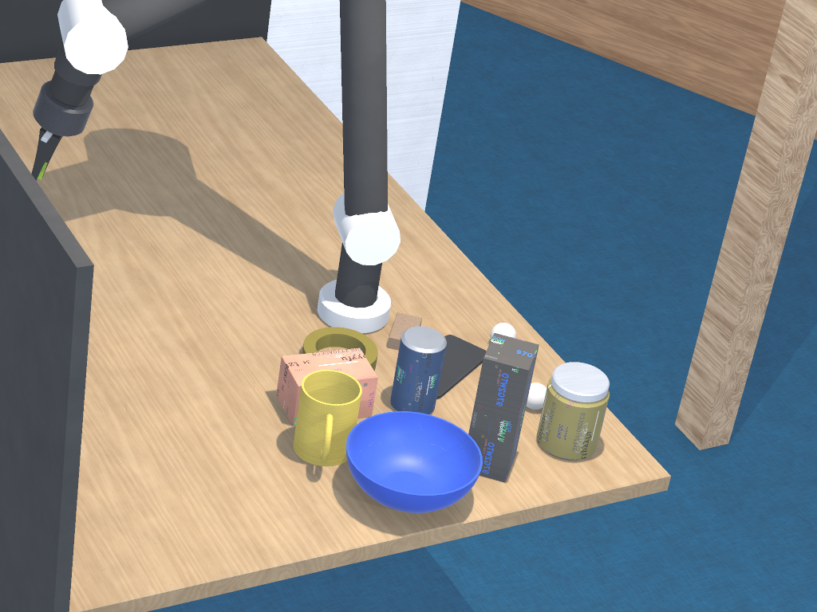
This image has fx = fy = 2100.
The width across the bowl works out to 0.19 m.
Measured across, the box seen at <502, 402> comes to 0.07 m.
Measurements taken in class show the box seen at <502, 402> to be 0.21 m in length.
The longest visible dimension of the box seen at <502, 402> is 0.21 m.
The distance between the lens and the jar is 3.01 m.
